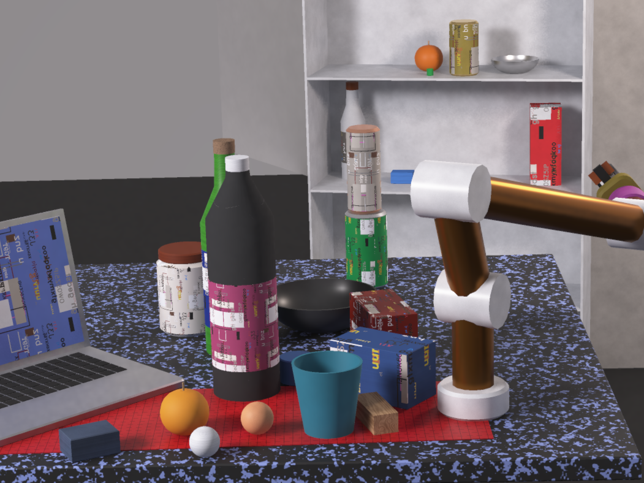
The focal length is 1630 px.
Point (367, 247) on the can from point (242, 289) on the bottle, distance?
The straight-line distance between point (367, 247) on the can and point (242, 289) on the bottle is 54cm.
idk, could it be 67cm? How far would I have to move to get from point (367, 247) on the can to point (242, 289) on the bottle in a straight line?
The distance from point (367, 247) on the can to point (242, 289) on the bottle is 54cm.
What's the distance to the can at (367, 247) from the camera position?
The z-distance from the camera to the can at (367, 247) is 257cm.
